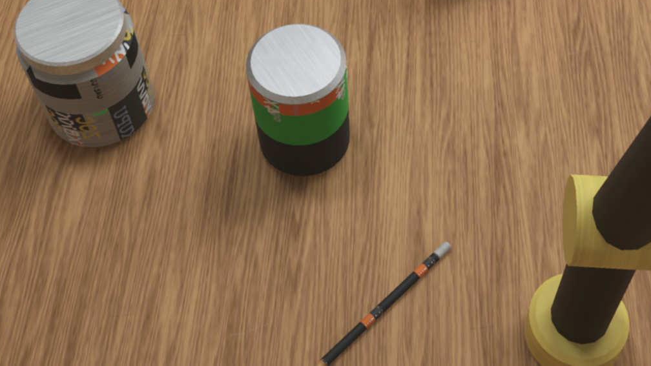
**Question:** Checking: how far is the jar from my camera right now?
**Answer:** 72.4 centimeters.

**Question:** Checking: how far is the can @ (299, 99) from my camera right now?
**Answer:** 70.2 centimeters.

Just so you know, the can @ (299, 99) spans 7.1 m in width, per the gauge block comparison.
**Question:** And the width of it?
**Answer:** About 7.1 centimeters, going by the photo. Is 7.1 m a typo?

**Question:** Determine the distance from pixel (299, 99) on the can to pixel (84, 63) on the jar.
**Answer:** 16.3 centimeters.

